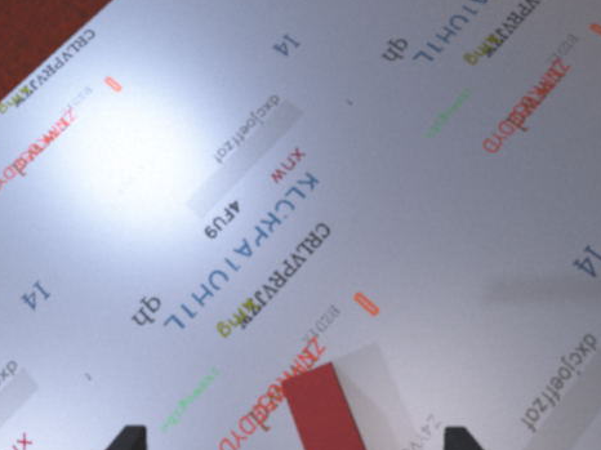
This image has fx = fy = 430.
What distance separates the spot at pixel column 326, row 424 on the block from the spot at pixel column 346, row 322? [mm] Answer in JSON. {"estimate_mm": 67}
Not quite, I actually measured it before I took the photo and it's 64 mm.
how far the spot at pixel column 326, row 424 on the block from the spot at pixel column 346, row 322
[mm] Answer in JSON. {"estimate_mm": 64}
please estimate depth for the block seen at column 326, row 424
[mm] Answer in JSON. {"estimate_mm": 233}
